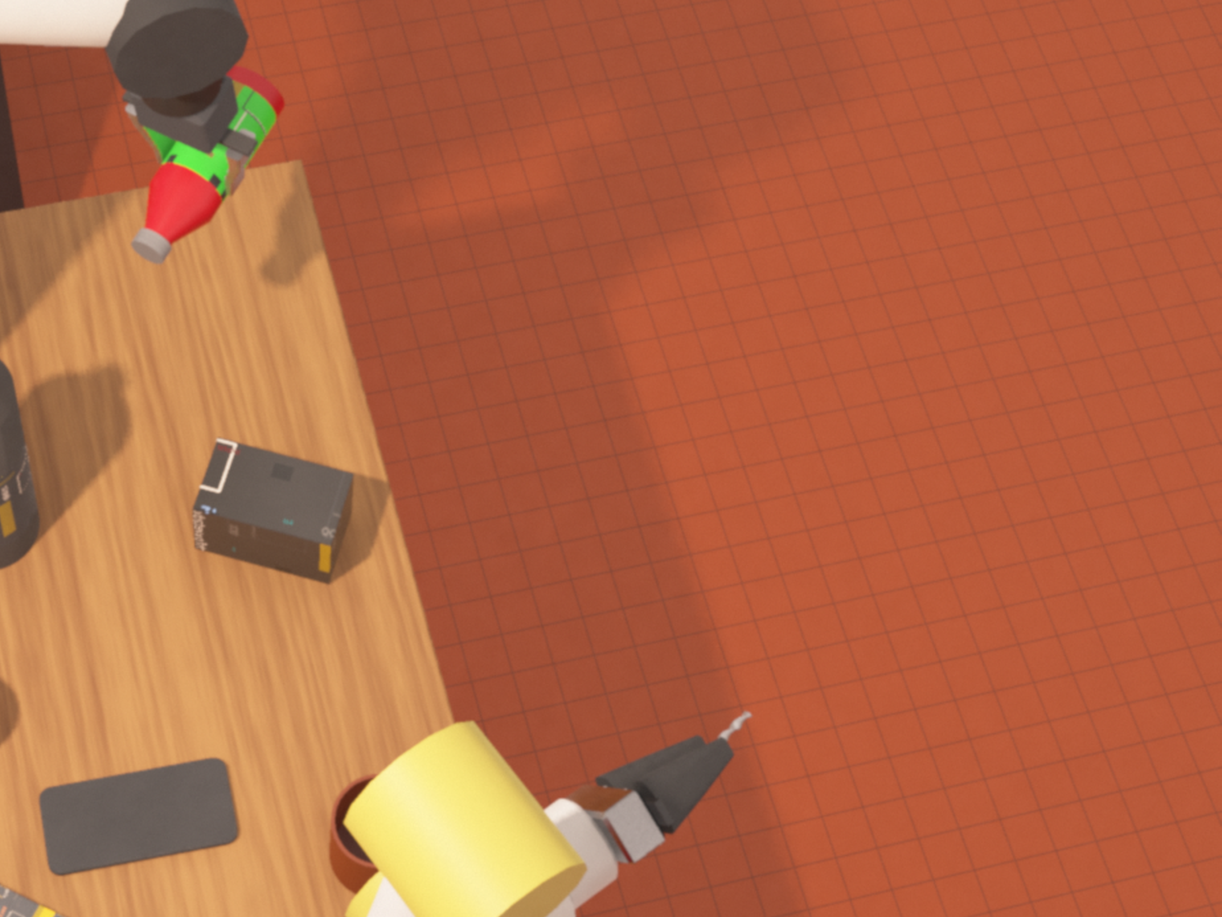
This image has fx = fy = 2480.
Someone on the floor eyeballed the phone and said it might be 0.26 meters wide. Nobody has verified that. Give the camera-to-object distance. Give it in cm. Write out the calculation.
Real span ≈ 7.2 cm
Endpoints: (129, 773), (145, 859)
Span in the image = sqrt((145 - 129)^2 + (859 - 773)^2) = 87 px
Distance = focal length * real span / span in the image = 2480 * 7.2 / 87 = 205.2 cm
